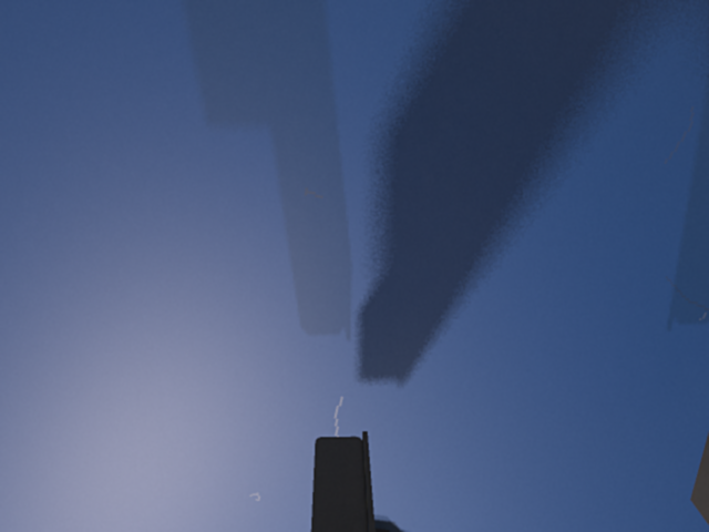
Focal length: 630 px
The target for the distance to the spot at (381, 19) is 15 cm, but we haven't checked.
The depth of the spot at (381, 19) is 12 cm.
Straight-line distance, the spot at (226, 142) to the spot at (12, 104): 4 cm.
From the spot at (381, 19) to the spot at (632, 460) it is 12 cm.
